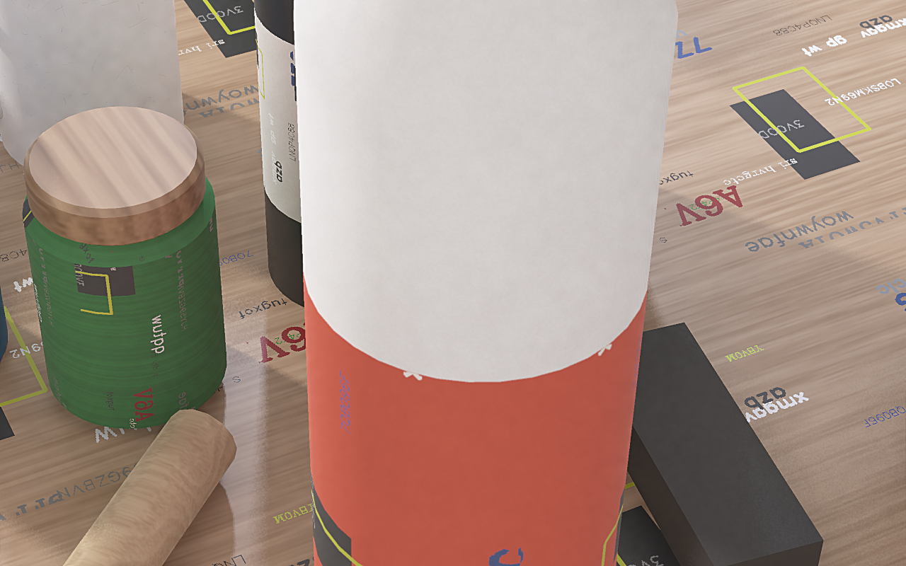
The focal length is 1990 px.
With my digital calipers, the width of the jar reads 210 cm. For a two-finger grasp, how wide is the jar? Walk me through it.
210 cm can't be right, so I'll go by the picture.
Distance: about 64.5 cm
Edge pixels: (32, 282), (218, 252)
Size in pixels = sqrt((218 - 32)^2 + (282 - 252)^2) = 188 px
Actual size = distance * size in pixels / focal length = 64.5 * 188 / 1990 = 6.1 cm
